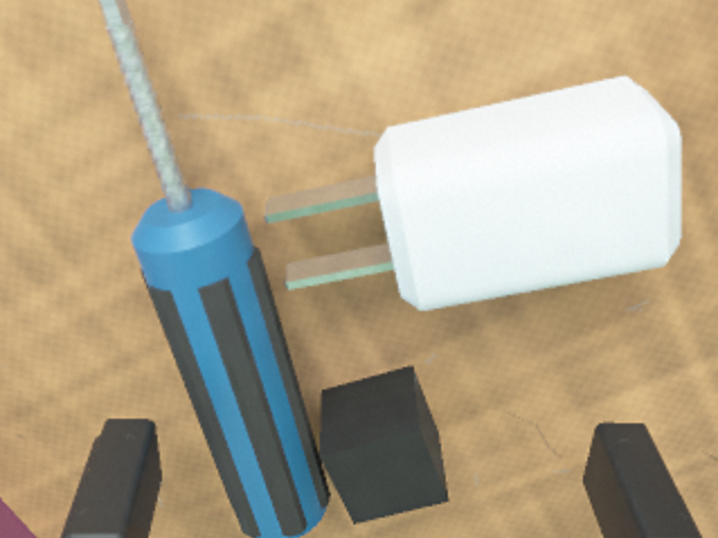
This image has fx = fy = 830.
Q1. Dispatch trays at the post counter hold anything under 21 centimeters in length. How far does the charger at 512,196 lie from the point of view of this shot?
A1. 12.1 centimeters

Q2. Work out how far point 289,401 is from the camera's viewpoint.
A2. 15.2 centimeters

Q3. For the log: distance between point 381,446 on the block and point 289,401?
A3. 1.9 centimeters

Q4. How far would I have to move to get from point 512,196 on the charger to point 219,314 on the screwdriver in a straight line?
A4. 4.9 centimeters

